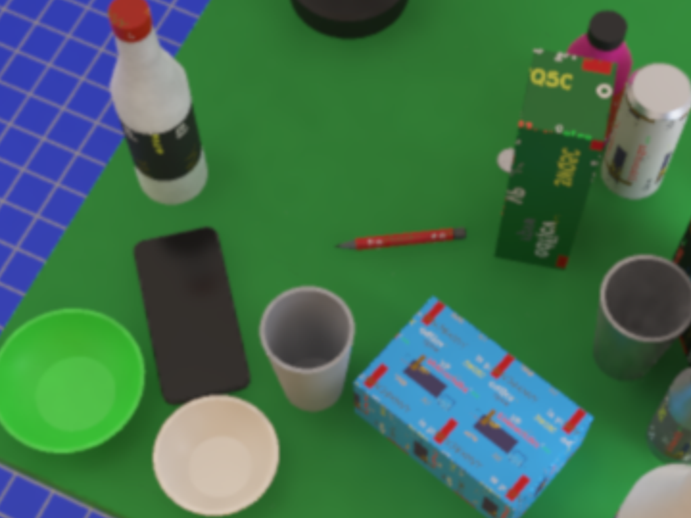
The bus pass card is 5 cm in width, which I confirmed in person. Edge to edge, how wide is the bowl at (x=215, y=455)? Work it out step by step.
Distance ≈ 105.5 cm
Endpoints: (162, 428), (270, 482)
Apparent size = √((270 − 162)² + (482 − 428)²) = 121 px
Focal length ≈ 1340 px
True size = distance × apparent size ÷ focal length = 105.5 × 121 ÷ 1340 = 9.5 cm
